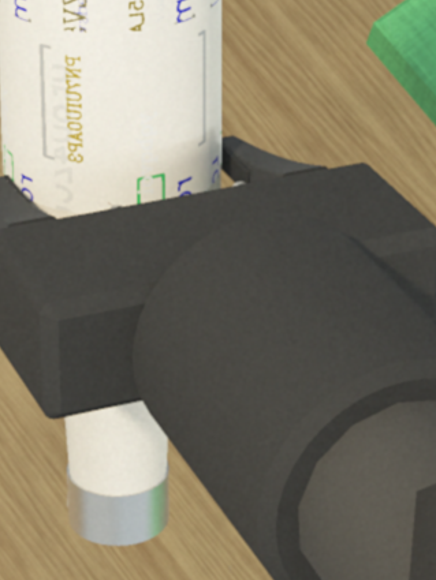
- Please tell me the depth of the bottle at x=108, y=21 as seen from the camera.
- The camera depth at the bottle at x=108, y=21 is 60.8cm.
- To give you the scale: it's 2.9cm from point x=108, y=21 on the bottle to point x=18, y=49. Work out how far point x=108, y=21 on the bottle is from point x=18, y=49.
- Going straight from point x=108, y=21 on the bottle to point x=18, y=49 covers 2.9cm.
